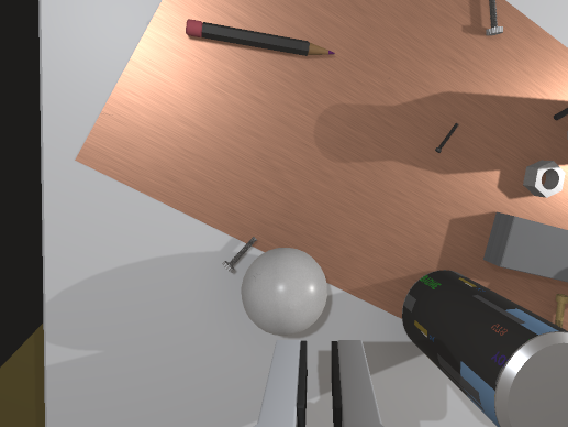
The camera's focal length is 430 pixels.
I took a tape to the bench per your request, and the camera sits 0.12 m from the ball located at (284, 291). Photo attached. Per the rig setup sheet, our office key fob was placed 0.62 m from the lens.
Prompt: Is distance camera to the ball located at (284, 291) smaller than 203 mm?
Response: Yes

